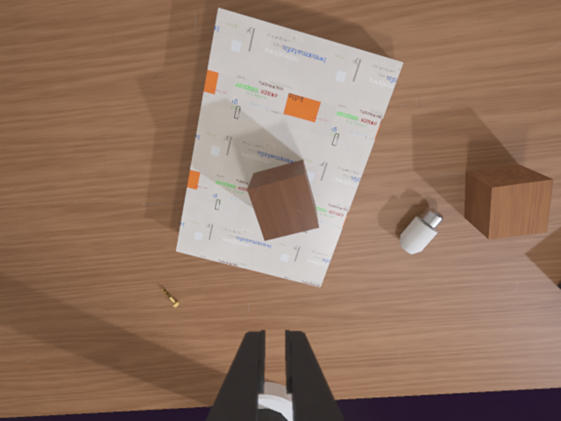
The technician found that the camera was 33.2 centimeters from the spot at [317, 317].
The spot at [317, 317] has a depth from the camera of 33.2 centimeters.
